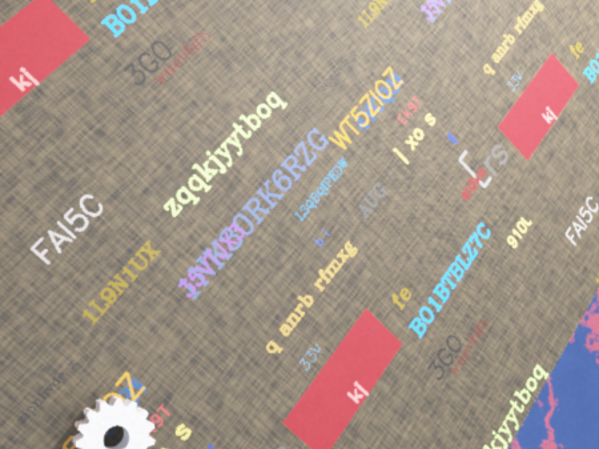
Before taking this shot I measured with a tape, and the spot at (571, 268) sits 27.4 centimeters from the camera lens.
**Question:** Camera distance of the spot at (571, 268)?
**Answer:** 27.4 centimeters

